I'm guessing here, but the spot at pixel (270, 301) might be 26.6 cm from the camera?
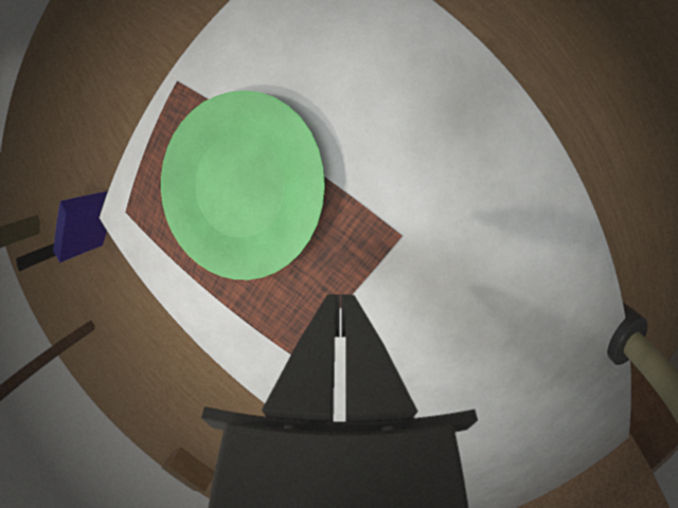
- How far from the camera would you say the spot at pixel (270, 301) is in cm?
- 29.4 cm.
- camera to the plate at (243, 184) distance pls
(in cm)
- 25.3 cm.
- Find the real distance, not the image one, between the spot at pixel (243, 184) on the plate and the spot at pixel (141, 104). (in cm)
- 125.6 cm.
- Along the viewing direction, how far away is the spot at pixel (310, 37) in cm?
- 20.2 cm.
